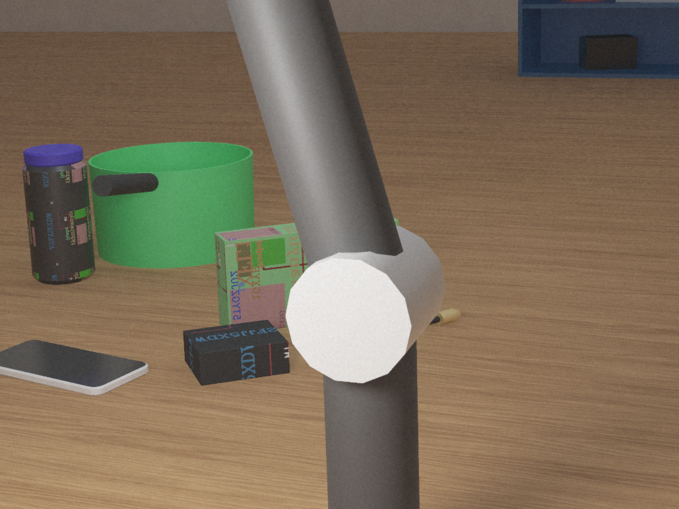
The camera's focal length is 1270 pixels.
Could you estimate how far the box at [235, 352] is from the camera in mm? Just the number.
1116
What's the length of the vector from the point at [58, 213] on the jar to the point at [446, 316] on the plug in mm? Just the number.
459
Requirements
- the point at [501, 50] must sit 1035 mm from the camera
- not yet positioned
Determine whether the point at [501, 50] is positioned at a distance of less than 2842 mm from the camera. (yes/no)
no
